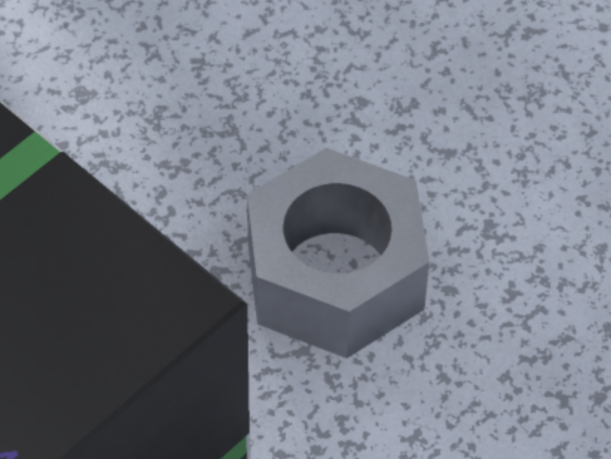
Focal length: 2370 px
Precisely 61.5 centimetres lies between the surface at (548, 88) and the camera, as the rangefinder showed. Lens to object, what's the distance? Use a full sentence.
Relative to the camera, the surface at (548, 88) sits at a depth of 61.5 centimetres.

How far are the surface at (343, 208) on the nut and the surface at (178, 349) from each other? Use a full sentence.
From the surface at (343, 208) on the nut to the surface at (178, 349) it is 10.3 centimetres.

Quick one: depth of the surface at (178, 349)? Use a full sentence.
The distance from the camera to the surface at (178, 349) is 48.7 centimetres.

